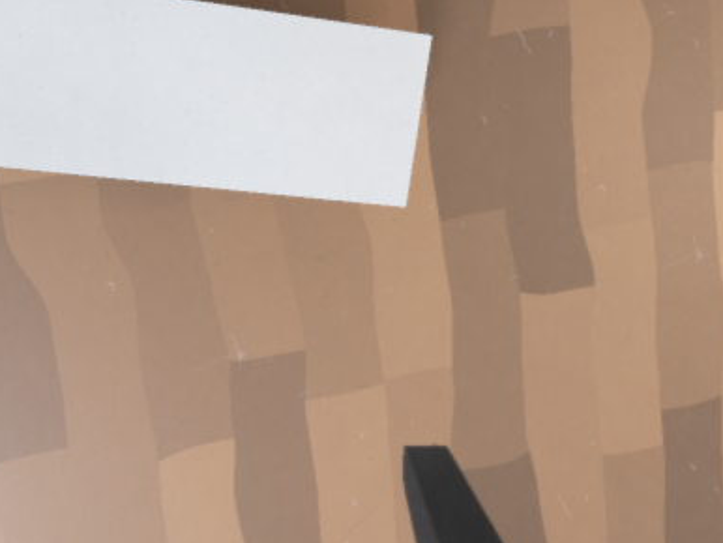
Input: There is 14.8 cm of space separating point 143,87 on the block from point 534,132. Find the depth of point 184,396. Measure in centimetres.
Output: about 31.9 centimeters
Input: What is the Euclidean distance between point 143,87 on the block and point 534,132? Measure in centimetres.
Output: 14.8 centimeters
